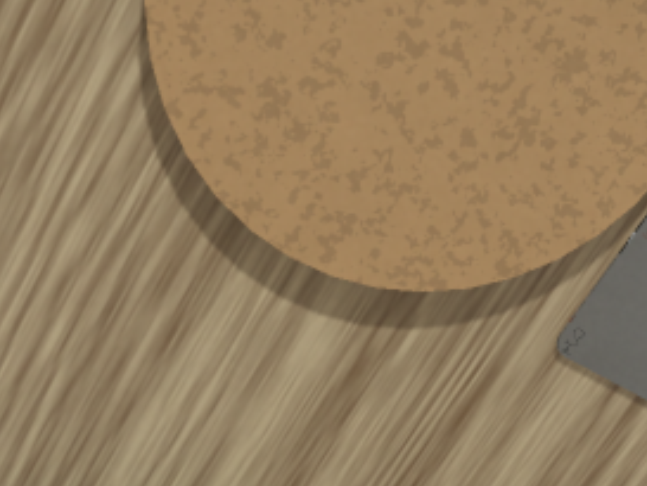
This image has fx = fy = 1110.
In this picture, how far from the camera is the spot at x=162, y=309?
192mm.

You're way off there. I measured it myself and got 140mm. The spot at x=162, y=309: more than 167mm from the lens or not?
Nope.

